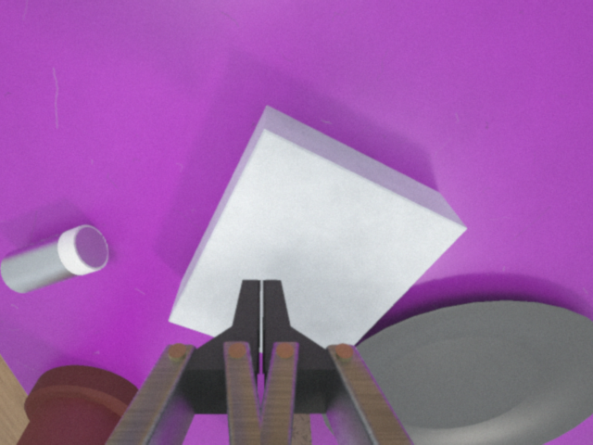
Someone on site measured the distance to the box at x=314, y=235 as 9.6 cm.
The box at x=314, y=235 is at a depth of 9.6 cm.
